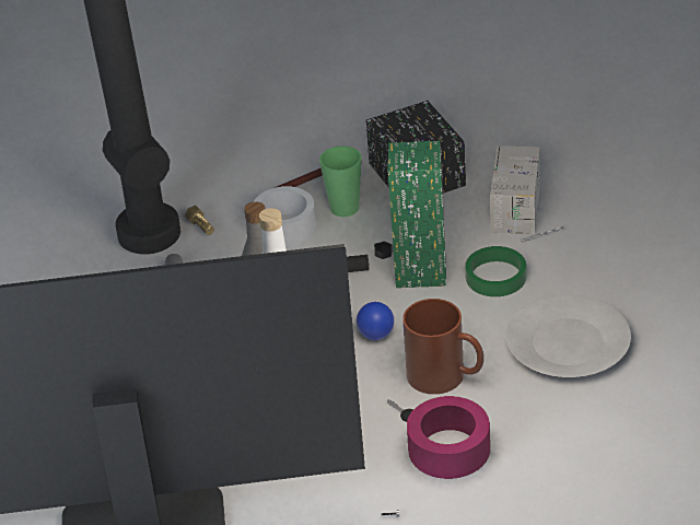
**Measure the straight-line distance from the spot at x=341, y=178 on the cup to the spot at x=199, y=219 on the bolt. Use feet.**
0.8 ft.

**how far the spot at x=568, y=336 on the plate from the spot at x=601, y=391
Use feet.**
0.4 ft.

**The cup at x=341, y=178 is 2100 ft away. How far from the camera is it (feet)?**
That 2100 ft doesn't fit this picture. I'd estimate 10.2 ft.

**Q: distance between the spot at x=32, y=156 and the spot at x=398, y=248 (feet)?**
2.4 ft.

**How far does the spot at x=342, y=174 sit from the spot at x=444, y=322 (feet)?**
1.2 ft.

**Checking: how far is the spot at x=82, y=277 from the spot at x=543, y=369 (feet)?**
2.6 ft.

